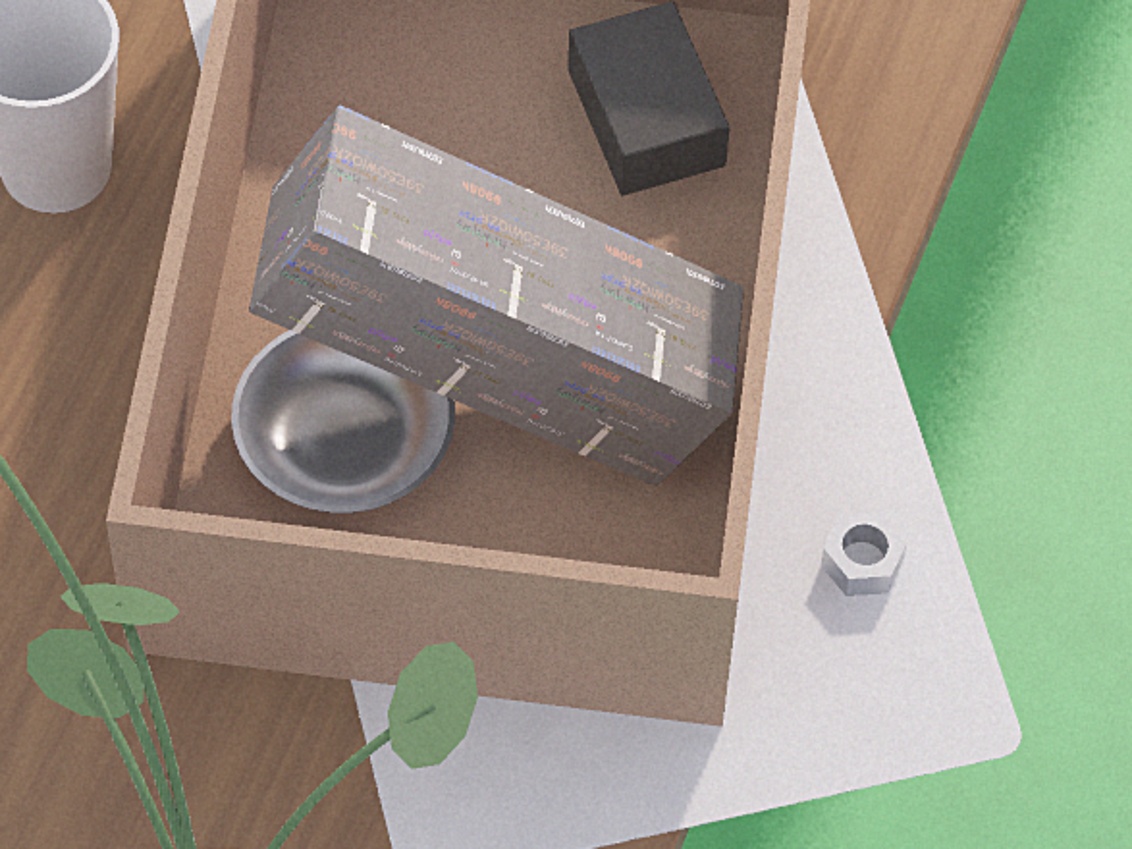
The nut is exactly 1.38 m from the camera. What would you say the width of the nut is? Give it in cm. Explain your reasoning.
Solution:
Depth ≈ 138.0 cm (your figure)
Endpoints: (822, 553), (903, 553)
Size in the image = 903 − 822 = 81 px
Focal length ≈ 4100 px
Actual size = depth × size in the image ÷ focal length = 138.0 × 81 ÷ 4100 = 2.7 cm
